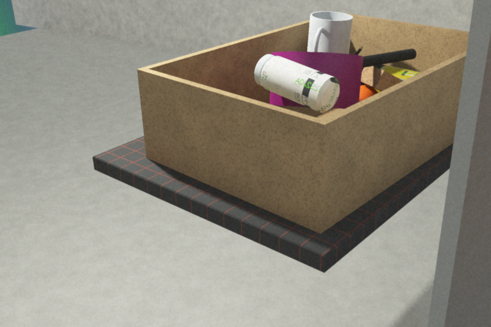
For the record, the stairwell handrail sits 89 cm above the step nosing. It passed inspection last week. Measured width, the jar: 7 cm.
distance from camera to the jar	115 cm
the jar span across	7 cm
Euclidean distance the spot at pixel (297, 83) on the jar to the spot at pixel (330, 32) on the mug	37 cm
